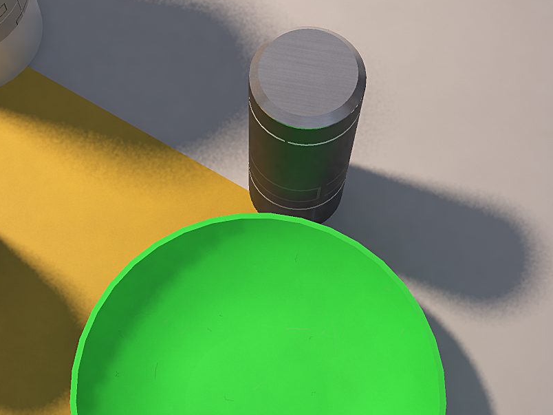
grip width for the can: 5.1 cm
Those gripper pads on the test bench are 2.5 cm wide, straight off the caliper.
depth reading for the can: 43.9 cm
